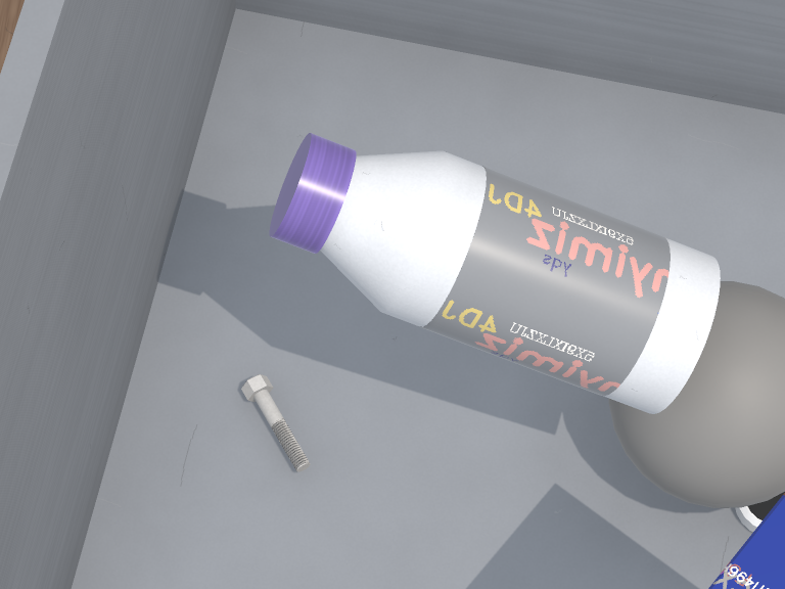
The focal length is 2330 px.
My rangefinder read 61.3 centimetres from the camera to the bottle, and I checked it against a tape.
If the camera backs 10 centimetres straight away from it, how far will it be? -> 71.3 centimetres
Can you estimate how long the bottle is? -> Around 12 centimetres
